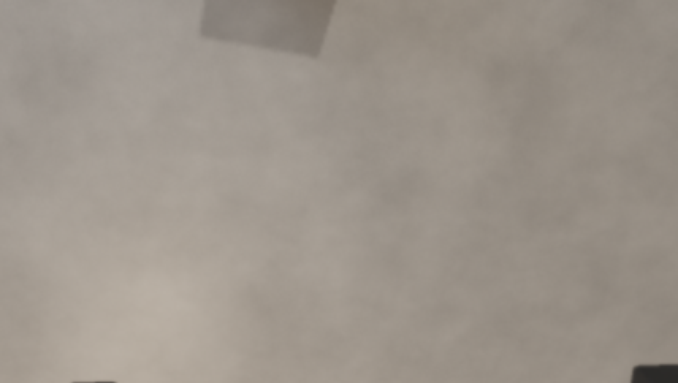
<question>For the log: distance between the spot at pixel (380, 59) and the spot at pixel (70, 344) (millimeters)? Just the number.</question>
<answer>252</answer>
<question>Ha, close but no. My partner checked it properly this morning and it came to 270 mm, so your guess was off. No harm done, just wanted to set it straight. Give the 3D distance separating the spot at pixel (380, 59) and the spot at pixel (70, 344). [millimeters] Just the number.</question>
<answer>270</answer>
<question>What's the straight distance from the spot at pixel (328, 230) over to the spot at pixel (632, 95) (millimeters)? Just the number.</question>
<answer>192</answer>
